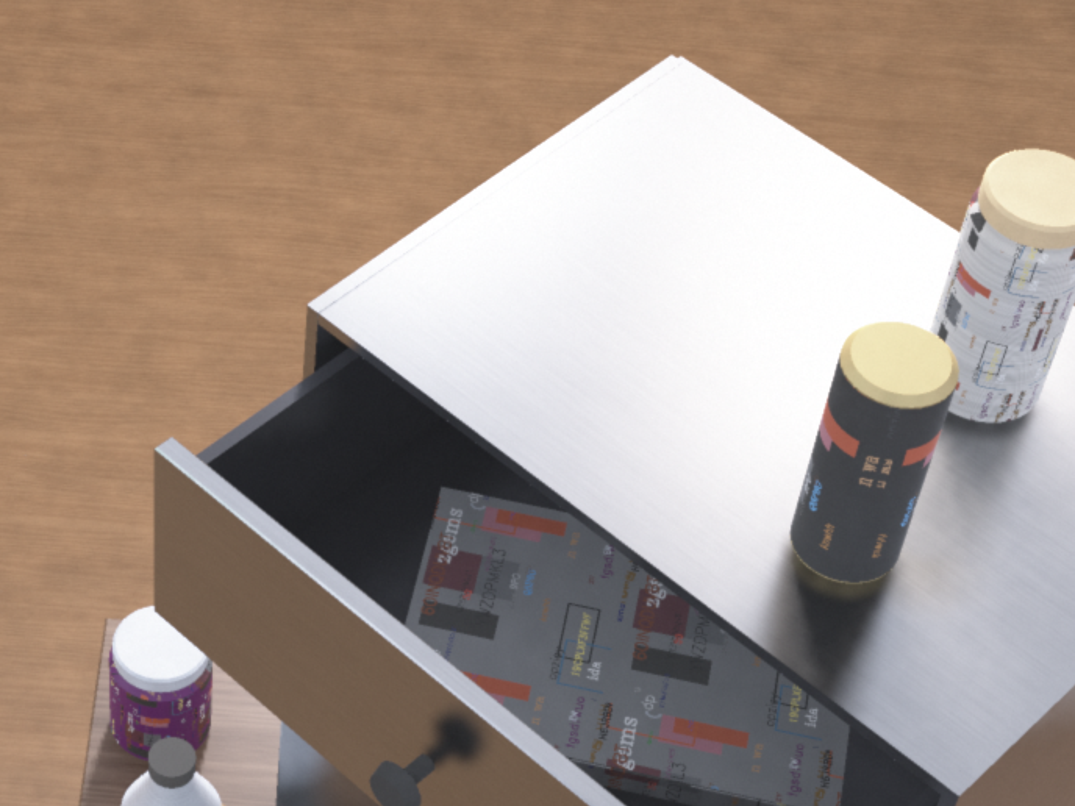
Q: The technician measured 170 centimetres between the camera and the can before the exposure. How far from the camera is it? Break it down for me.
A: Distance from the camera ≈ 170.0 cm (as stated)
Answer: 170.0 cm
